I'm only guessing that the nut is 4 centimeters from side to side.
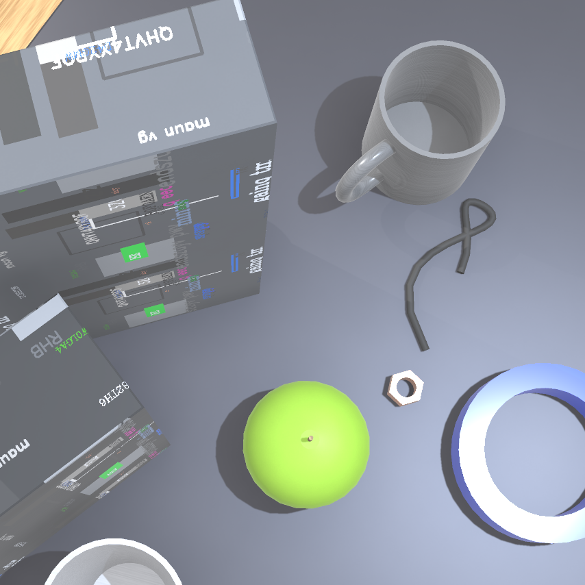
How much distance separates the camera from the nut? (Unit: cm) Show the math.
True size ≈ 2.2 cm
Edges: (392, 376), (418, 400)
Size in the image = √((418 − 392)² + (400 − 376)²) = 35 px
Focal length ≈ 1110 px
Depth = focal length × true size ÷ size in the image = 1110 × 2.2 ÷ 35 = 69.8 cm
